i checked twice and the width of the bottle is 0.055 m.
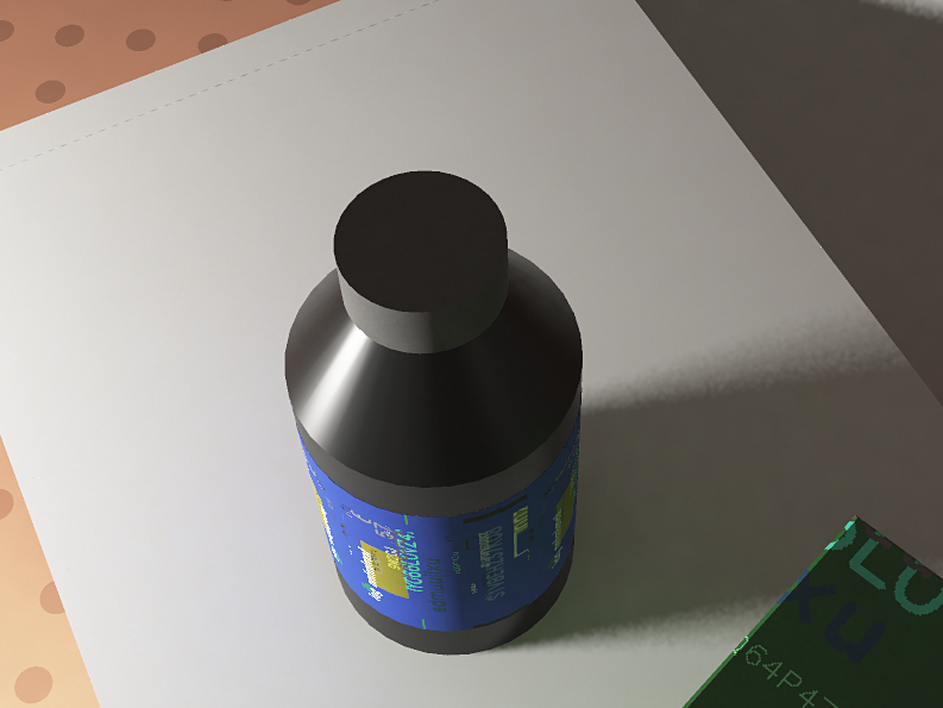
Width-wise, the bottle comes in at 0.055 m.
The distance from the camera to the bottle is 0.278 m.
